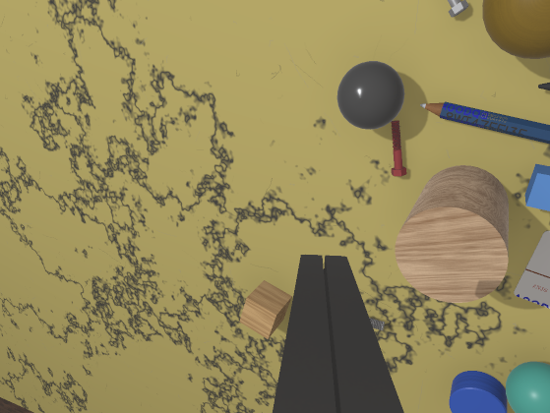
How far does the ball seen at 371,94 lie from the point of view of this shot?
0.247 meters
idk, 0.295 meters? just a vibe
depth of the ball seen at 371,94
0.247 meters
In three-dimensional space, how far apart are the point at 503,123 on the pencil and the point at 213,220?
0.256 meters
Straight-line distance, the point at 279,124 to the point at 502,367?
0.254 meters
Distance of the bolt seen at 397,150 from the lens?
0.285 meters
